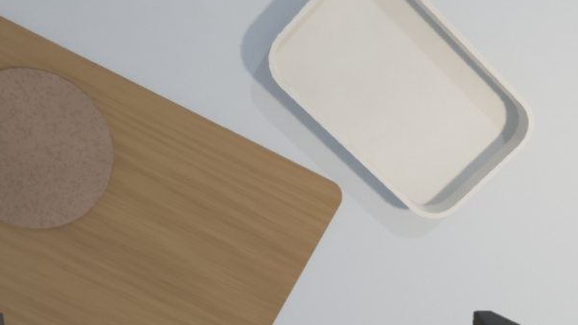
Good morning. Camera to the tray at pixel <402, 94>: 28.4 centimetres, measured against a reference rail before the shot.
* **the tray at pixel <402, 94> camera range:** 28.4 centimetres
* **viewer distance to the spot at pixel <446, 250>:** 30.6 centimetres
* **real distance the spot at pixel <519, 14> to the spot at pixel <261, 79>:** 12.1 centimetres
